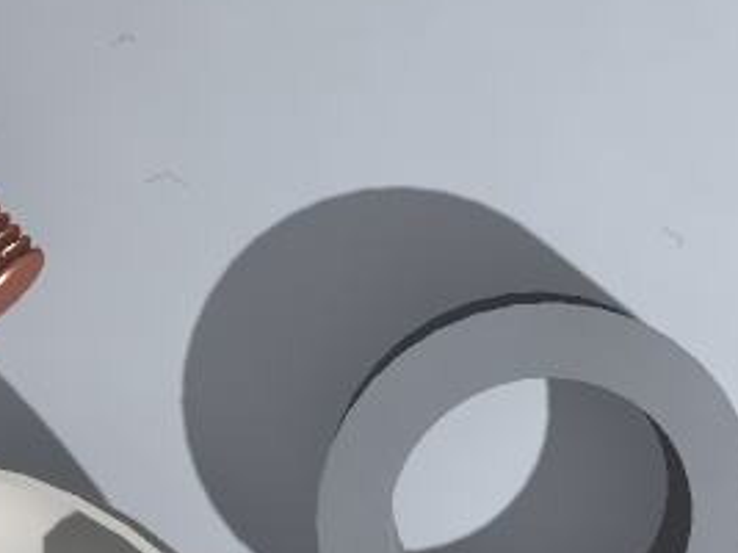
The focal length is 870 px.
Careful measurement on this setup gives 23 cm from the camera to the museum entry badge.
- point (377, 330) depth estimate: 22.4 cm
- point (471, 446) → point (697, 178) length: 9.3 cm
